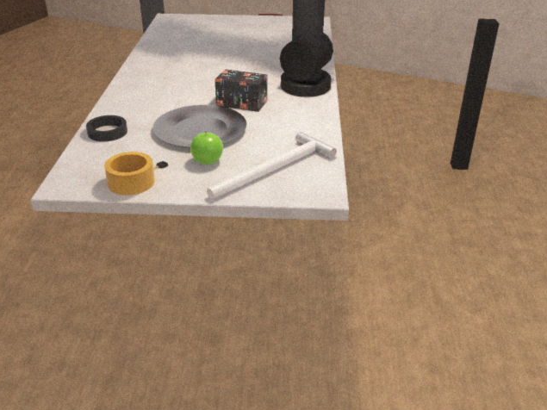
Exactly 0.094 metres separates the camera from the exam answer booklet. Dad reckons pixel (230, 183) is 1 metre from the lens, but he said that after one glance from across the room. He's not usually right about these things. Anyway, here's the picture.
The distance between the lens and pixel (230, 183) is 1.27 metres.
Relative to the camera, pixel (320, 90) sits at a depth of 1.68 metres.
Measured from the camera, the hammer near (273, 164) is 1.34 metres away.
